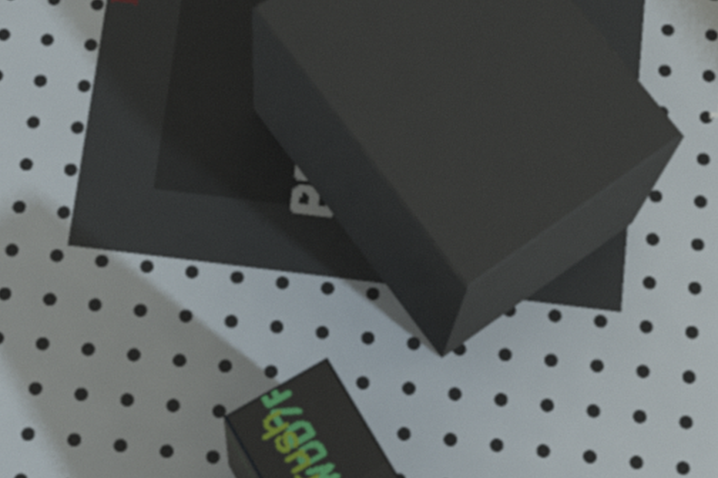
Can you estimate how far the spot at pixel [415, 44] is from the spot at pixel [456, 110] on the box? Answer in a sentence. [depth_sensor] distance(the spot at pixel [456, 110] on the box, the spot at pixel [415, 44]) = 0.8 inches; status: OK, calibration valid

It's 0.8 inches.

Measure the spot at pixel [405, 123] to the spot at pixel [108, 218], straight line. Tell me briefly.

4.5 inches

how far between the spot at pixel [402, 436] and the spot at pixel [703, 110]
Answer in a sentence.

I get 5.2 inches.

